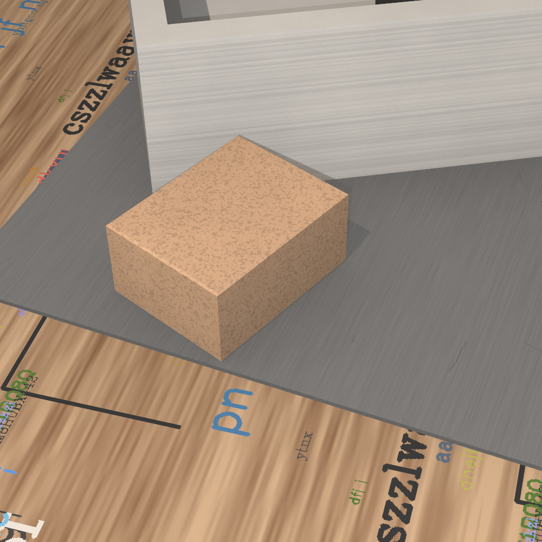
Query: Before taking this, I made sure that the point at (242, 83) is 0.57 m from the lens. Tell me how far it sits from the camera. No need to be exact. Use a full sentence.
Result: Seen from the camera, the point at (242, 83) lies at a depth of 0.57 m.
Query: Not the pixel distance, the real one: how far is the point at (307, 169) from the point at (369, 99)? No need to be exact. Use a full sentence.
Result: A string stretched from the point at (307, 169) to the point at (369, 99) would measure 0.05 m.
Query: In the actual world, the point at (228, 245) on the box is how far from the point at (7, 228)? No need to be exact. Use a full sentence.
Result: Between the point at (228, 245) on the box and the point at (7, 228), the distance is 0.14 m.
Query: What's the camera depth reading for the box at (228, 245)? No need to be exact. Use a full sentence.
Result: The camera is separated from the box at (228, 245) by 0.52 m.
